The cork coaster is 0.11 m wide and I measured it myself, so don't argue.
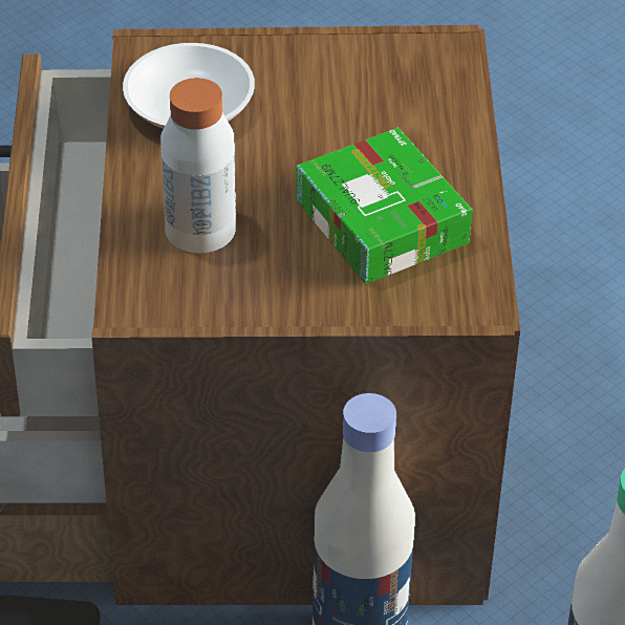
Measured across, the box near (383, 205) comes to 0.08 m.
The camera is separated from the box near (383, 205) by 1.26 m.
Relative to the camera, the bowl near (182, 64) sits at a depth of 1.38 m.
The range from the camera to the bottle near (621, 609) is 1.22 m.
